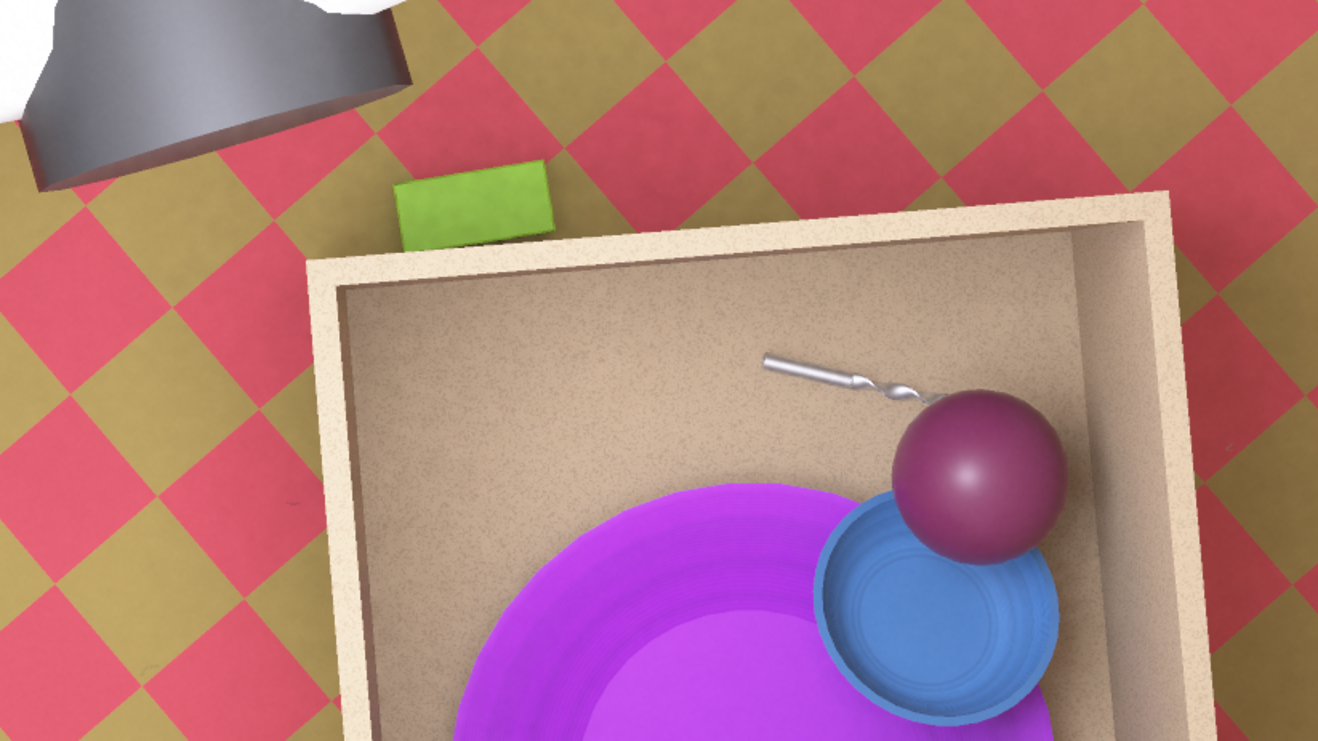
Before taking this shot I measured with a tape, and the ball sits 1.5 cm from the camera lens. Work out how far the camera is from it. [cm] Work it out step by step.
1.5 cm can't be right, so I'll go by the picture.
Real size ≈ 5.6 cm
Opposite edges: (892, 477), (1068, 477)
Apparent size = 1068 − 892 = 176 px
Focal length ≈ 4820 px
Distance from the camera = focal length × real size / apparent size = 4820 × 5.6 / 176 = 153.4 cm
